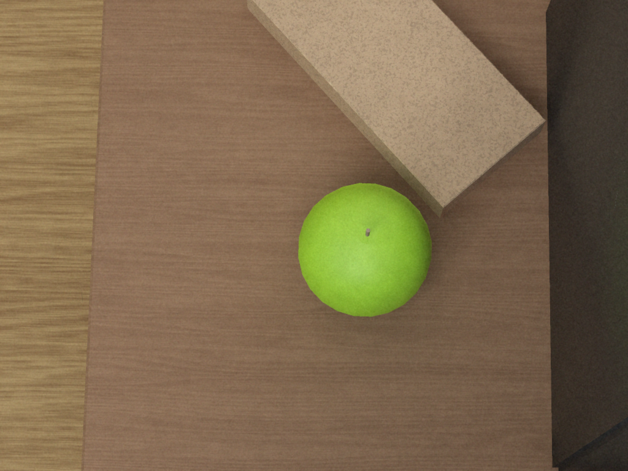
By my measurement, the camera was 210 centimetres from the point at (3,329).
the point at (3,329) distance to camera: 210 centimetres
